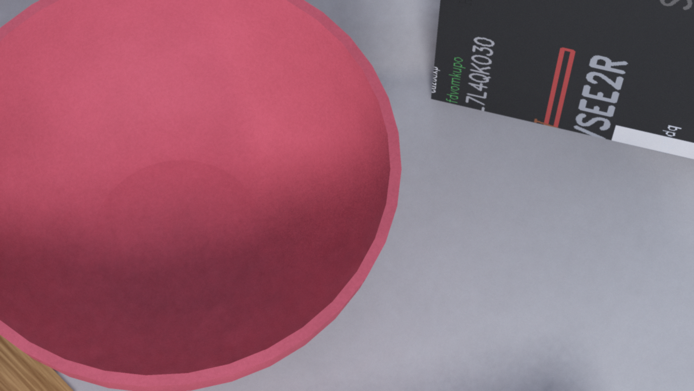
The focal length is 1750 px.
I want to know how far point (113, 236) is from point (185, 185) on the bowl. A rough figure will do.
~1 inch.
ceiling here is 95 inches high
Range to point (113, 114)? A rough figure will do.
~20 inches.
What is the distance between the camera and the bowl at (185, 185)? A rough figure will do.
~20 inches.
